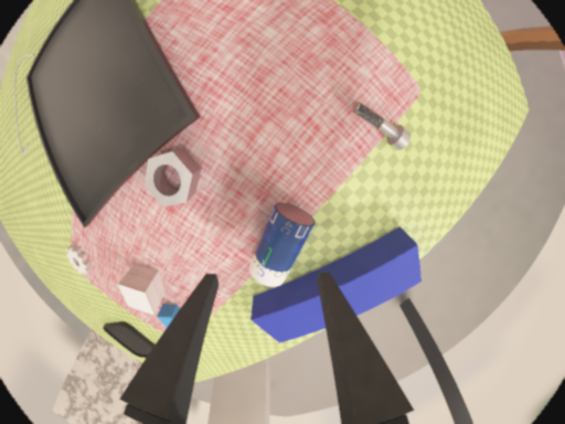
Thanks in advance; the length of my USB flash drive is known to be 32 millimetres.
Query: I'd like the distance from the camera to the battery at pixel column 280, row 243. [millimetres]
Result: 140
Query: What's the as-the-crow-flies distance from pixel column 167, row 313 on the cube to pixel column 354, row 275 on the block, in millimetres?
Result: 218
